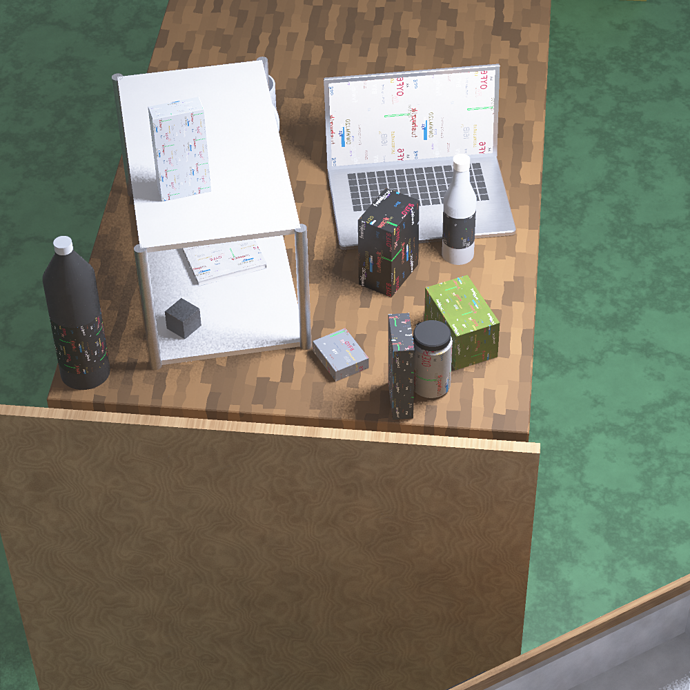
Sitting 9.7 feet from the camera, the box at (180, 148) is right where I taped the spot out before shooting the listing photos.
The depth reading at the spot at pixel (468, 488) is 8.8 feet.
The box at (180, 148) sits 9.7 feet from the camera.
